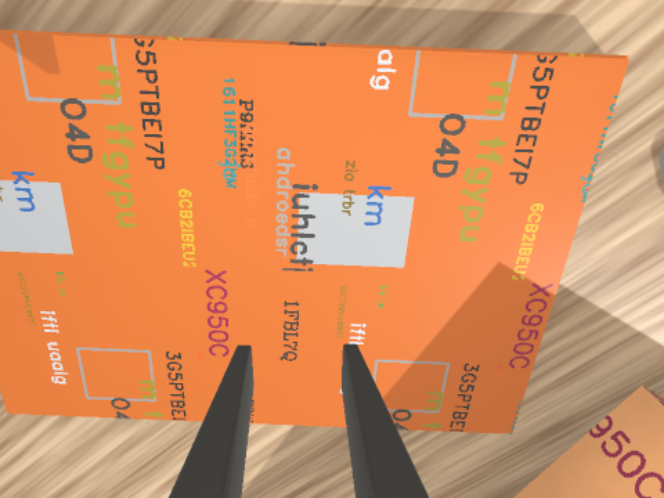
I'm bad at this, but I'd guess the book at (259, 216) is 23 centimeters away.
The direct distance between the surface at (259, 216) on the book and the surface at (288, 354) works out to 6 centimeters.
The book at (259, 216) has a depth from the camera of 15.1 centimeters.
